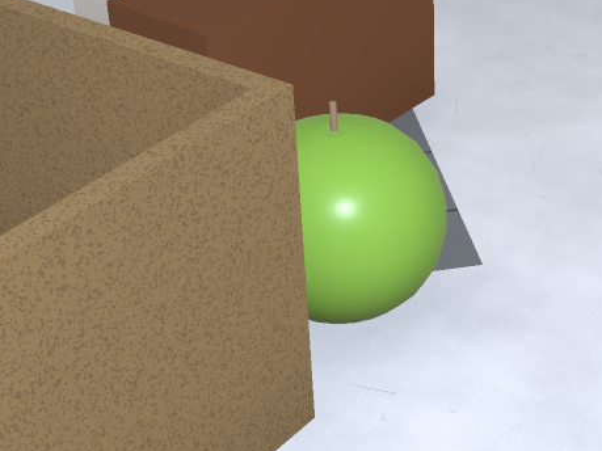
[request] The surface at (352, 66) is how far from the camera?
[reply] That's 0.602 meters.
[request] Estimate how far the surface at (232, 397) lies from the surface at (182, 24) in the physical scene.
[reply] roughly 0.168 meters
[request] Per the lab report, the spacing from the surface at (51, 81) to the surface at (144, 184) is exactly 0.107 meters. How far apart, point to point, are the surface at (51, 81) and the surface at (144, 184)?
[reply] I'll go with the given 0.107 meters.
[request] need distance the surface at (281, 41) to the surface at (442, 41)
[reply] It comes to 0.158 meters.
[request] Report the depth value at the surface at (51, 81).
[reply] The camera is 0.456 meters from the surface at (51, 81).
